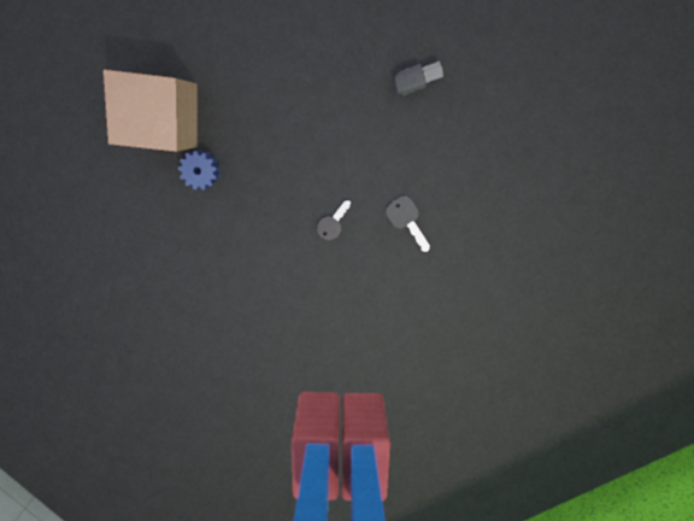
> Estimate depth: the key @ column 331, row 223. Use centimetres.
39.1 cm
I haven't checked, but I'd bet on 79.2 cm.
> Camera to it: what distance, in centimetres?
39.1 cm
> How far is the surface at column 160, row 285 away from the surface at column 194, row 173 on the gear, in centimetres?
12.1 cm
